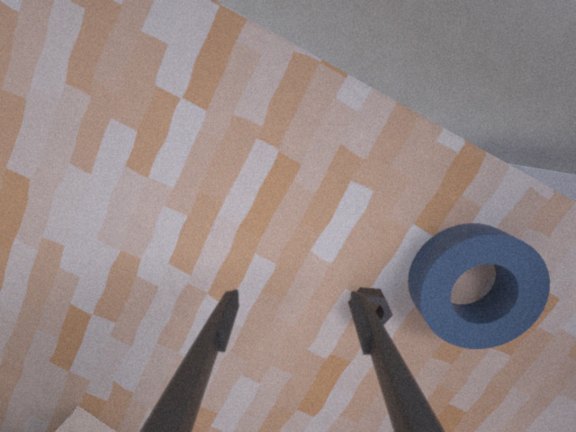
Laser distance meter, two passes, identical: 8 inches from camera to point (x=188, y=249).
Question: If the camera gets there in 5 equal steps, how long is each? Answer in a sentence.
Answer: That would be 1.6 inches.

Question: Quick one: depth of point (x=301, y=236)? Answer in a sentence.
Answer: The camera is 7.8 inches from point (x=301, y=236).

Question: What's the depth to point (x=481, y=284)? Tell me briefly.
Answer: 8 inches from the camera.

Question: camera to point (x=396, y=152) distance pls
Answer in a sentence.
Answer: The camera is 7.3 inches from point (x=396, y=152).

